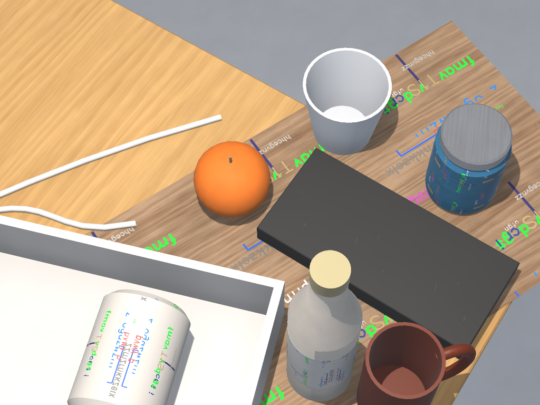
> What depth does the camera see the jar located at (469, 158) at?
0.956 m
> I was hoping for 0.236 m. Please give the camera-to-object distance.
0.956 m
